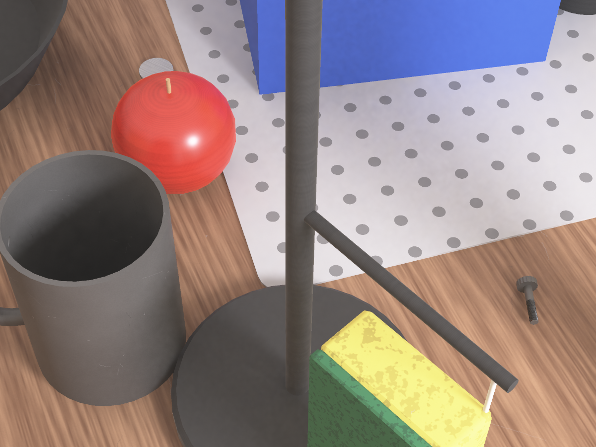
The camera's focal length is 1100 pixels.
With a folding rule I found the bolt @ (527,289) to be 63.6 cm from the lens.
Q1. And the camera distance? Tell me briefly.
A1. The camera sees the bolt @ (527,289) at a depth of 63.6 cm.

